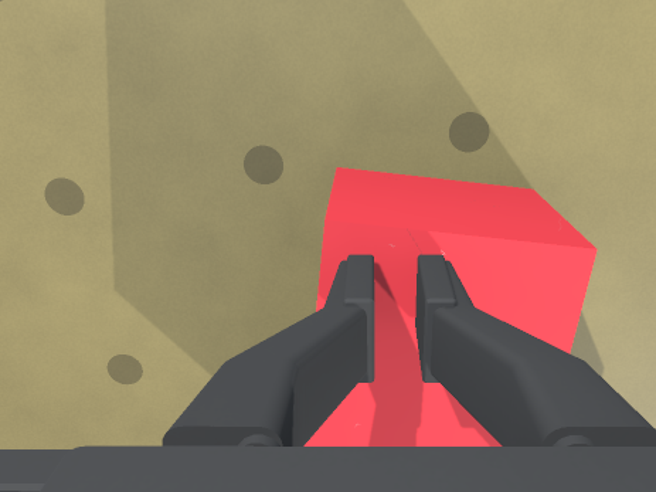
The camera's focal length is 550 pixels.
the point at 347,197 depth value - 12.8 cm
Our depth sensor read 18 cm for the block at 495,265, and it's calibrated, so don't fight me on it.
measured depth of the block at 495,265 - 18 cm
